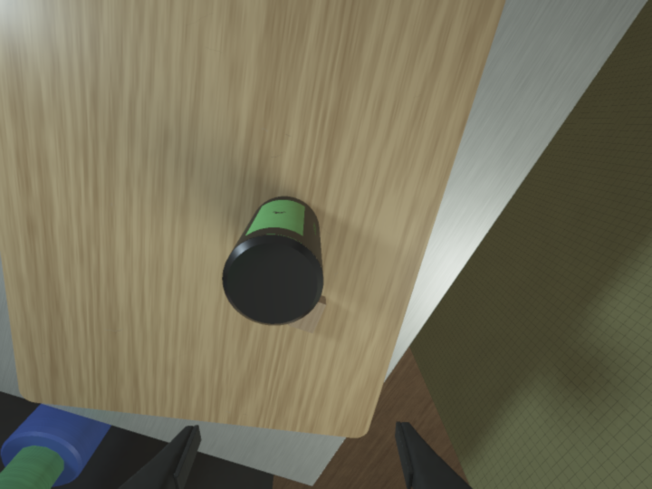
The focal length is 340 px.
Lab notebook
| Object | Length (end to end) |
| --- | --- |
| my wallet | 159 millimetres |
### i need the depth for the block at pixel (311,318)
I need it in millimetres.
348 millimetres

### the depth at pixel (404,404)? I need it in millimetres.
1401 millimetres

